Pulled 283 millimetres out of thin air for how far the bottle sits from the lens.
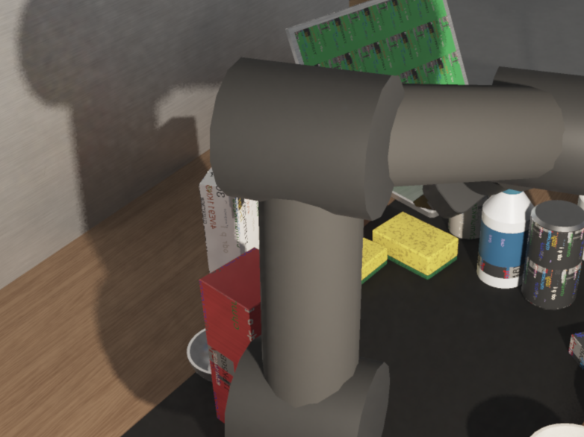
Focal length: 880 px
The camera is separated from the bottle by 1071 millimetres.
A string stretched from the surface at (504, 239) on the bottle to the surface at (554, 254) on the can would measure 69 millimetres.
